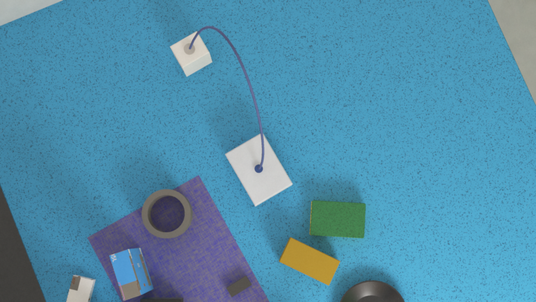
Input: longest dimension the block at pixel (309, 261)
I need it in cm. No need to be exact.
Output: 11 cm
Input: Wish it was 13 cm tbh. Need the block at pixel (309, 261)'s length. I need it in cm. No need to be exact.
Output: 11 cm
